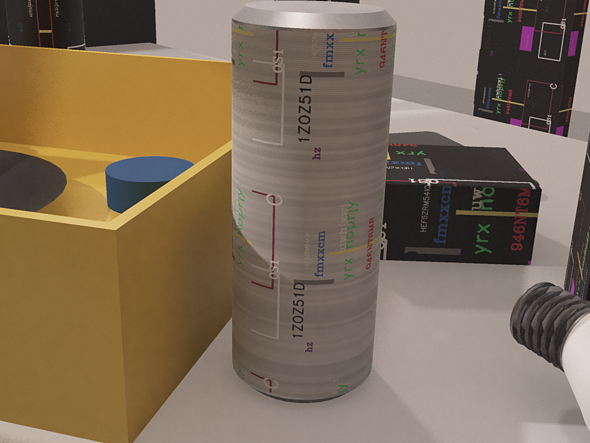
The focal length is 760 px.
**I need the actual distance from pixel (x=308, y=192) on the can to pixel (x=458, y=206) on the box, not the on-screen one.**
16.1cm

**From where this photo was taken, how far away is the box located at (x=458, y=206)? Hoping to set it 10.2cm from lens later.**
37.9cm

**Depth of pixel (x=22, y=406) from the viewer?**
25cm

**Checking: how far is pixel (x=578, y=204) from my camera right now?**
34.7cm

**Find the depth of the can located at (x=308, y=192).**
23.8cm

